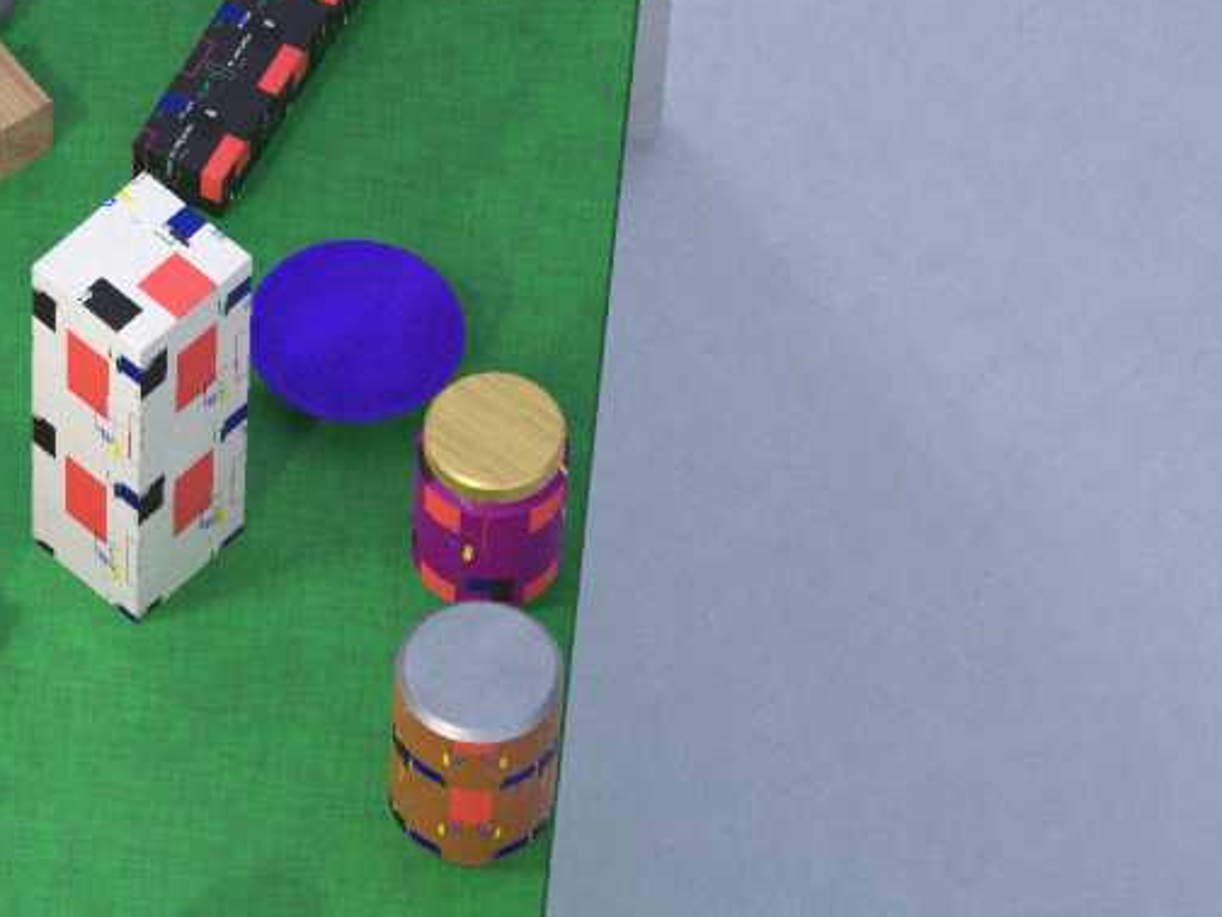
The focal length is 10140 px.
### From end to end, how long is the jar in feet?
0.3

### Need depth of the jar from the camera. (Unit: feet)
14.7

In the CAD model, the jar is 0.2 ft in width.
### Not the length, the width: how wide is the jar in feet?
0.2

